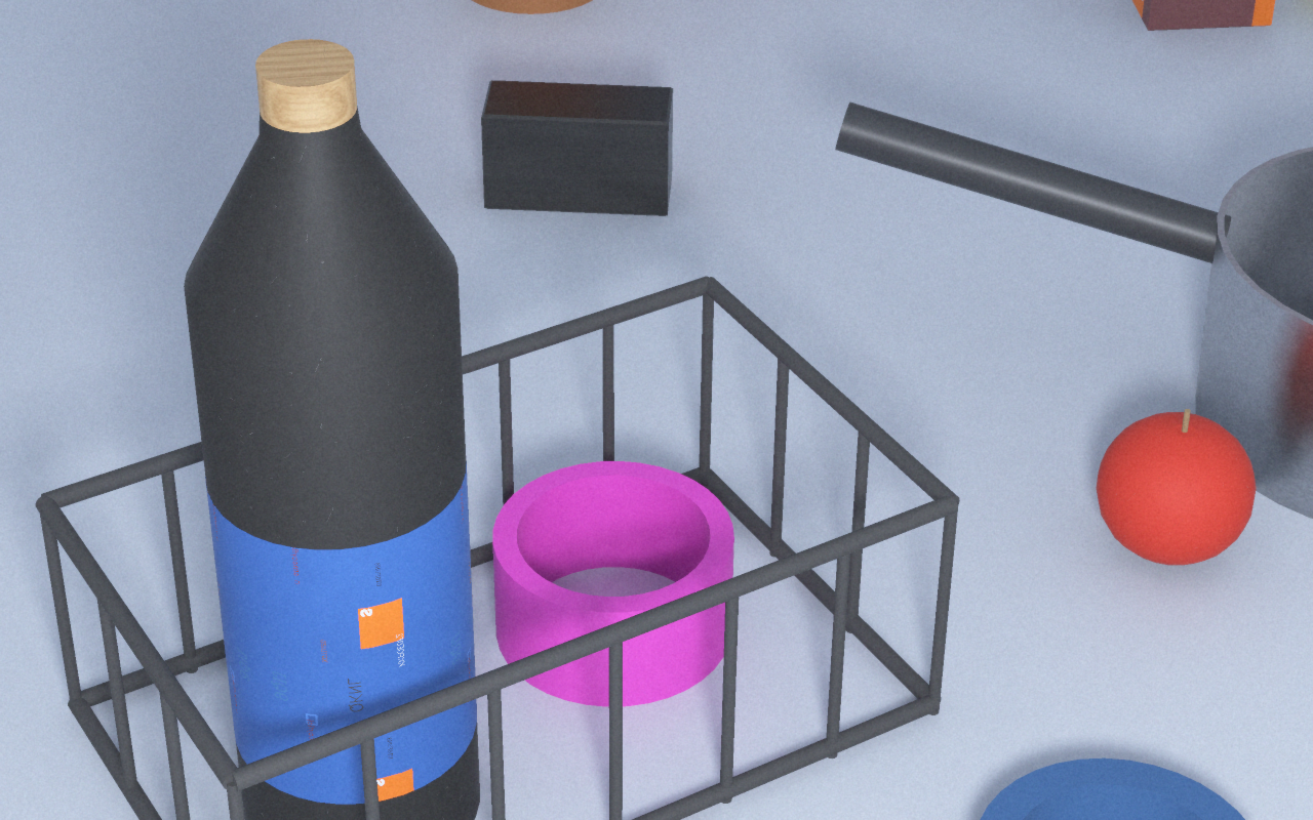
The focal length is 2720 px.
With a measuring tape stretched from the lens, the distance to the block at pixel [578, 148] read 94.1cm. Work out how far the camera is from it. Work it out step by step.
Distance = 94.1 cm (as stated)
Answer: 94.1 cm
